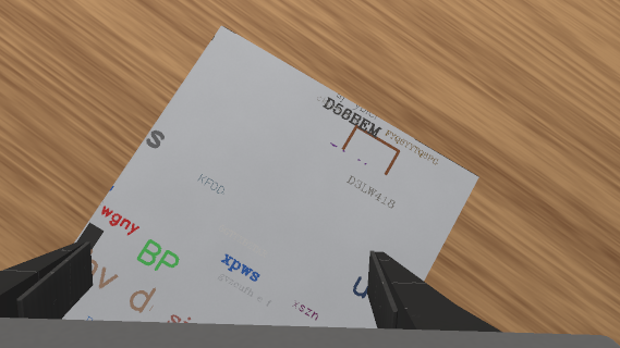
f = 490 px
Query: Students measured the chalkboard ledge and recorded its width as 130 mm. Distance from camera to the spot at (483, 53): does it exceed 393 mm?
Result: No
